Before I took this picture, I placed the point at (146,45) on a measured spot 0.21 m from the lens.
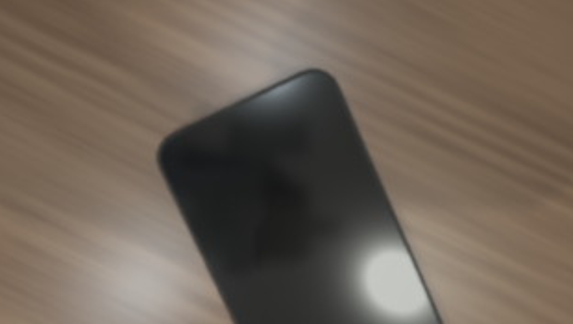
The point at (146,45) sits 0.21 m from the camera.
